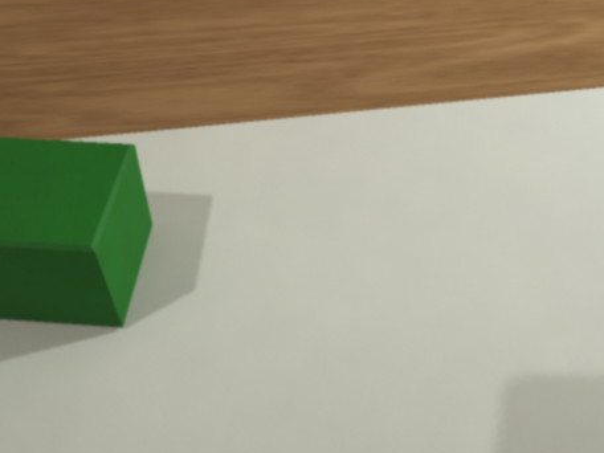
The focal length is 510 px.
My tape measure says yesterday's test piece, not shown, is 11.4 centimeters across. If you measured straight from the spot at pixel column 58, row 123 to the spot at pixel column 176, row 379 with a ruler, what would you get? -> Estimated: 53 centimeters.
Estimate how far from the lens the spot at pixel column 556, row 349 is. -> I'd say 18.1 centimeters.
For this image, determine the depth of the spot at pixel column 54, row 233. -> Maybe 14.1 centimeters.
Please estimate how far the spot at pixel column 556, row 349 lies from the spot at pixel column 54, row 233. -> Estimated: 16.7 centimeters.
